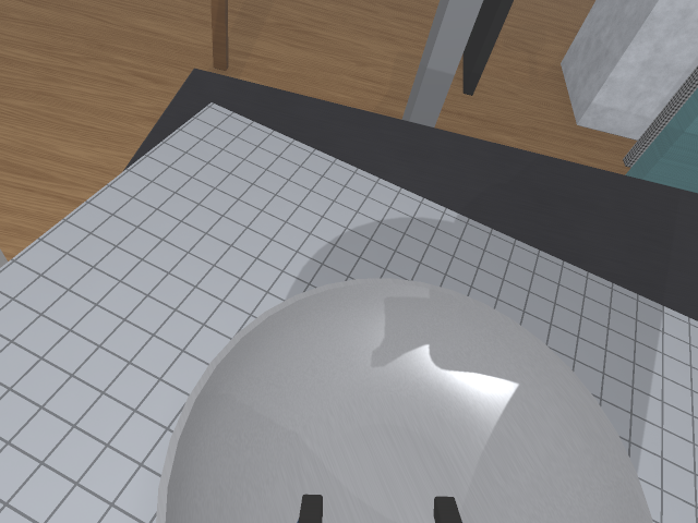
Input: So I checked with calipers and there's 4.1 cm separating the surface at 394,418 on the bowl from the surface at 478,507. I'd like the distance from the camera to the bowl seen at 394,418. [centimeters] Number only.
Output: 18.4
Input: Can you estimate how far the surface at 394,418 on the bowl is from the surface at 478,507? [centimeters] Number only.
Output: 4.1
